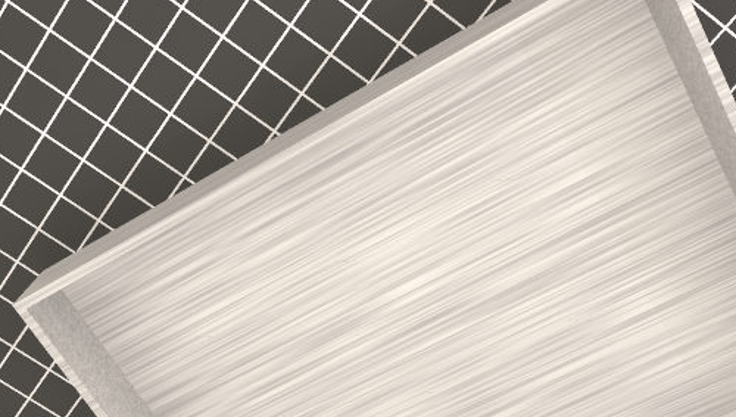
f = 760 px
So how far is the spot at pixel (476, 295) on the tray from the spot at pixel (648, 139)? 8 cm
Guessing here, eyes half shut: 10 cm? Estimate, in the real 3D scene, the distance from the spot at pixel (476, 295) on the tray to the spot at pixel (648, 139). 8 cm
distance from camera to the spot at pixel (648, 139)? 27 cm
